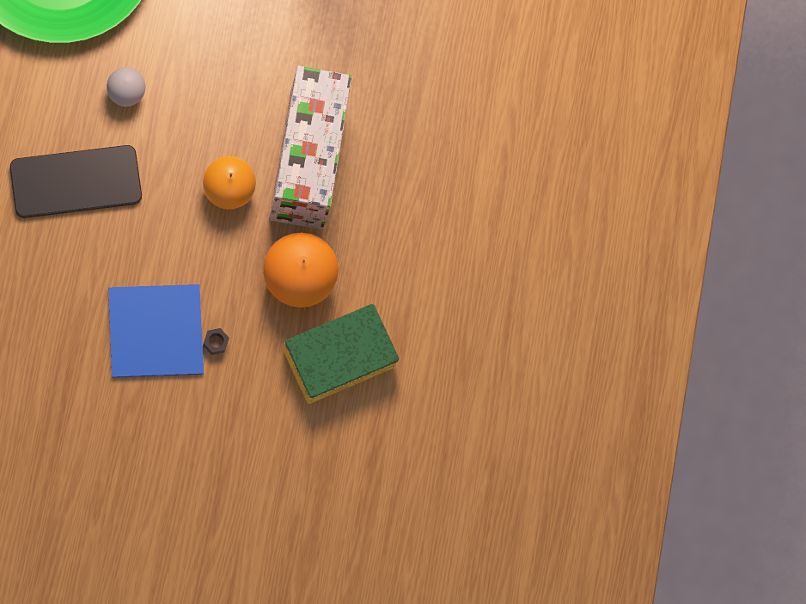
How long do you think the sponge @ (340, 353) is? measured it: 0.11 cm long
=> 0.11 cm can't be right. It looks like about 0.11 m.
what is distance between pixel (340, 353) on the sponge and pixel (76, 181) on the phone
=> ~0.36 m.
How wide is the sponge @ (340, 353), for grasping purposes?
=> ~0.08 m.
